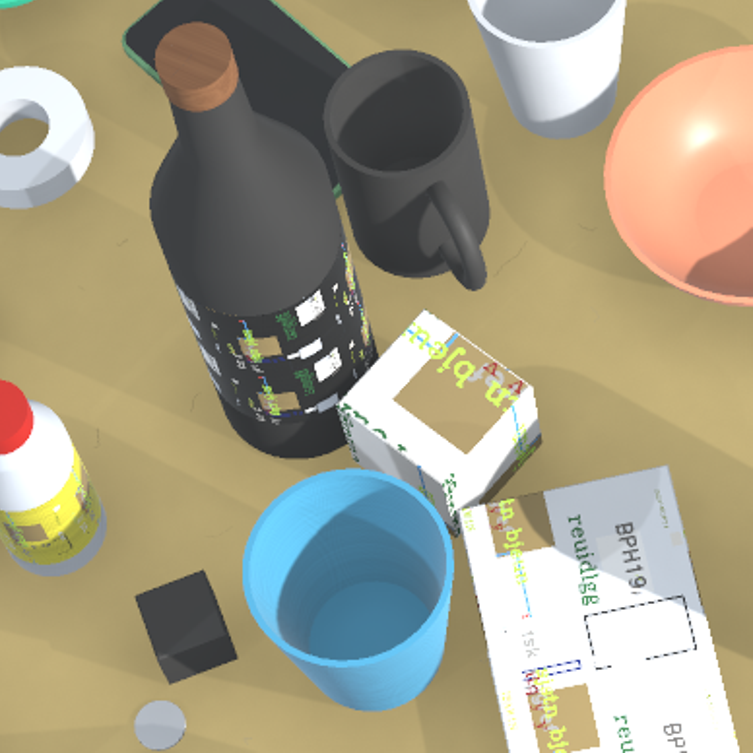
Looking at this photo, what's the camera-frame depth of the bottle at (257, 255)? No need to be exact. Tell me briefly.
Roughly 1.4 m.

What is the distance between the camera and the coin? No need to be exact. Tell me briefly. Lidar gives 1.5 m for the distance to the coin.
1.5 m.

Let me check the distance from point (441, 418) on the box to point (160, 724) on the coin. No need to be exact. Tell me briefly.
Straight line: 0.2 m.

